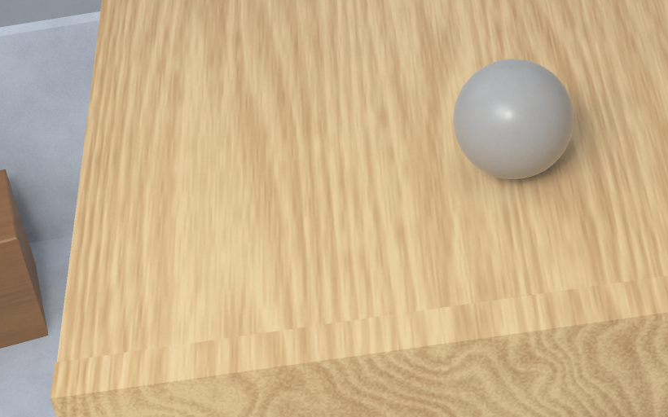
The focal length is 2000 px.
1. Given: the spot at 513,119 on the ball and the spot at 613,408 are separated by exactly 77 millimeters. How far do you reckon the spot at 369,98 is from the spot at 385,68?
16 millimeters
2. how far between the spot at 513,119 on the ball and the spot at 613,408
77 millimeters
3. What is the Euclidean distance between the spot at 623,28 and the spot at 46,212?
267 millimeters
